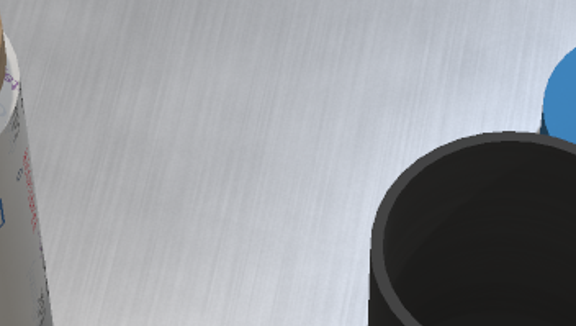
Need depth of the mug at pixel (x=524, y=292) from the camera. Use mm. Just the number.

753

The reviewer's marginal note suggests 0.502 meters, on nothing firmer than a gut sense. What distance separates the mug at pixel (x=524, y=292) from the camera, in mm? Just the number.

753

